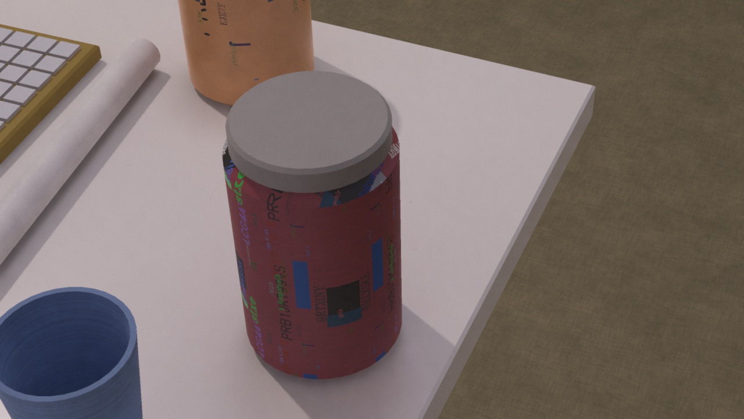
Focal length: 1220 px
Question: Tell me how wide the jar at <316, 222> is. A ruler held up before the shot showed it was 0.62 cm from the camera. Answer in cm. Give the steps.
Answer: 0.62 cm can't be right, so I'll go by the picture.
Distance ≈ 61.6 cm
Edges: (232, 226), (400, 223)
Apparent span = √((400 - 232)² + (226 - 223)²) = 168 px
True span = distance × apparent span / focal length = 61.6 × 168 / 1220 = 8.5 cm
